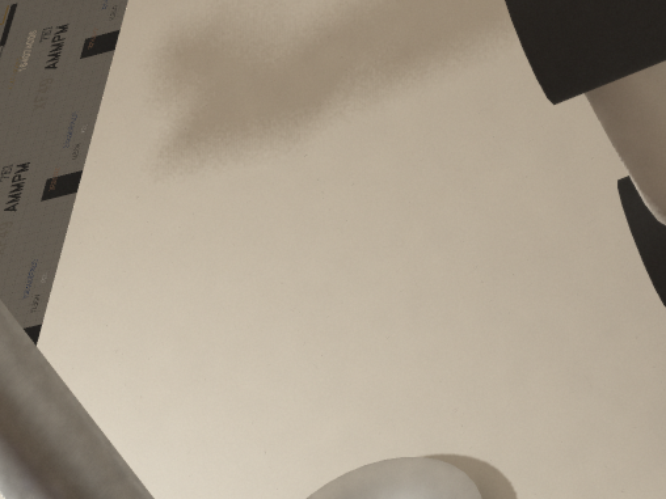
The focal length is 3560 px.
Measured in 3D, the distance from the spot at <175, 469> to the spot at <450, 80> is 0.5 meters.
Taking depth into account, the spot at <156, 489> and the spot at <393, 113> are 0.4 meters apart.
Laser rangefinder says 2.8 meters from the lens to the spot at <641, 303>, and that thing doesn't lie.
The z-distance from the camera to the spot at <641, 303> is 2.8 meters.
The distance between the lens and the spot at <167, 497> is 2.9 meters.
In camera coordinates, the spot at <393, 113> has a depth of 3.1 meters.
